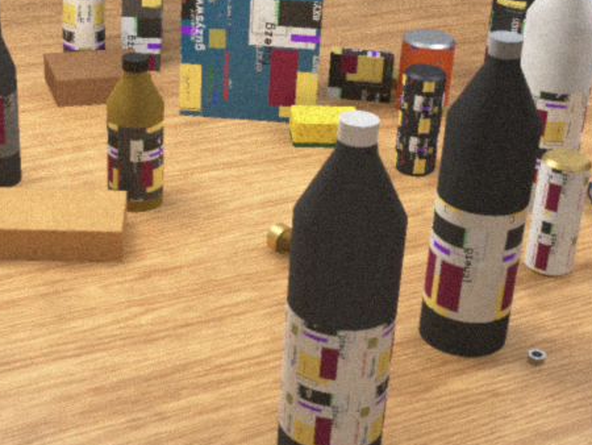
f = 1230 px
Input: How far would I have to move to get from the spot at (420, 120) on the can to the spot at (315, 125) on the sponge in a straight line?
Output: The 3D distance between the spot at (420, 120) on the can and the spot at (315, 125) on the sponge comes to 15.3 cm.
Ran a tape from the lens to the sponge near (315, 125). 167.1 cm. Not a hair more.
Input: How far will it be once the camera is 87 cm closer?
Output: That would be 80.1 cm.
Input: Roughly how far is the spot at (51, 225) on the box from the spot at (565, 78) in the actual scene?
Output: In the real scene, the spot at (51, 225) on the box and the spot at (565, 78) are separated by 62.6 cm, point to point.
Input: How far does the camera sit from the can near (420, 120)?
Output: The camera depth at the can near (420, 120) is 158.3 cm.
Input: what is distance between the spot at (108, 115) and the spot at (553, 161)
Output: Between the spot at (108, 115) and the spot at (553, 161), the distance is 51.5 cm.
